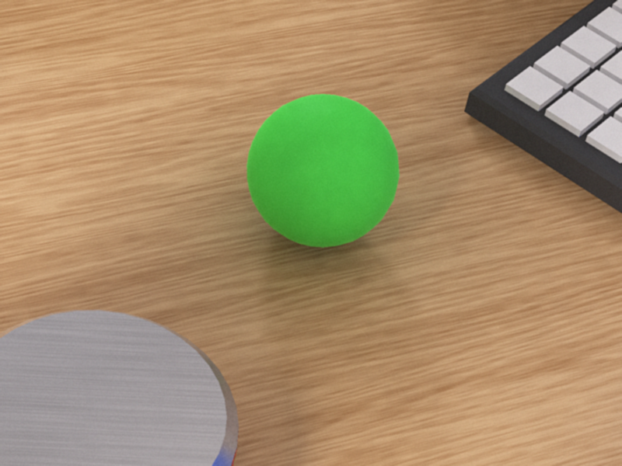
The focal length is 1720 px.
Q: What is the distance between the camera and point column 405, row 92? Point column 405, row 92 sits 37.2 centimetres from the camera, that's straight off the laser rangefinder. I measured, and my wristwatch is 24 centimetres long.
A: 37.2 centimetres.
